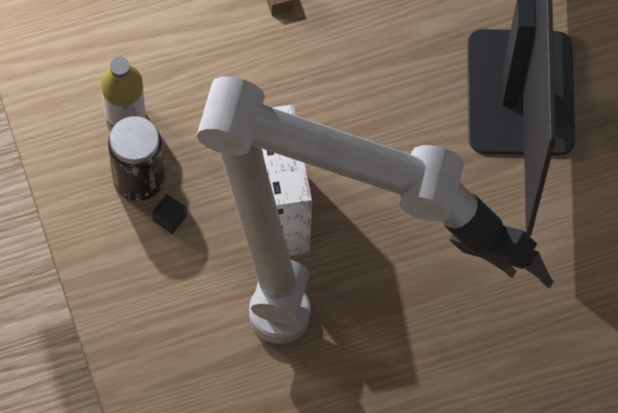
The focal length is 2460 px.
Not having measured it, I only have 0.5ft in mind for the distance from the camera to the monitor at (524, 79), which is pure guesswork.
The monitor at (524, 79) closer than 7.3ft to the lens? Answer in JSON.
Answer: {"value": false}
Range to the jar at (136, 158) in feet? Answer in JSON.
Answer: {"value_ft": 12.2}
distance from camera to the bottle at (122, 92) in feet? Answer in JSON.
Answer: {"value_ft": 12.4}
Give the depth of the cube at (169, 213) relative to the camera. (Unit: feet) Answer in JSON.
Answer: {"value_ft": 12.5}
